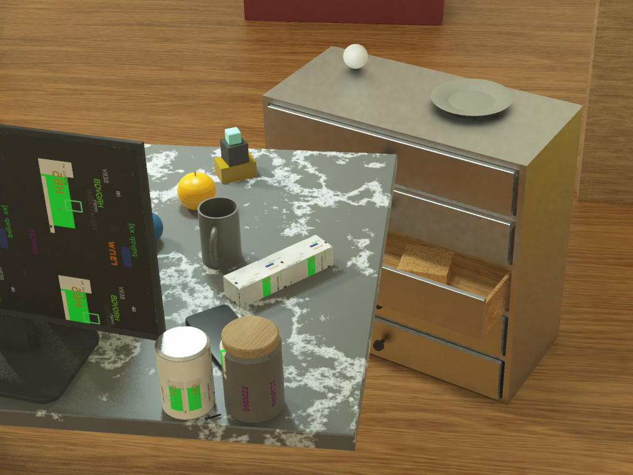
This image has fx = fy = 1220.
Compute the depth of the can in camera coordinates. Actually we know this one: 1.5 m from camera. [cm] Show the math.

Depth = 150.0 cm, as given
So the depth is 150.0 cm.
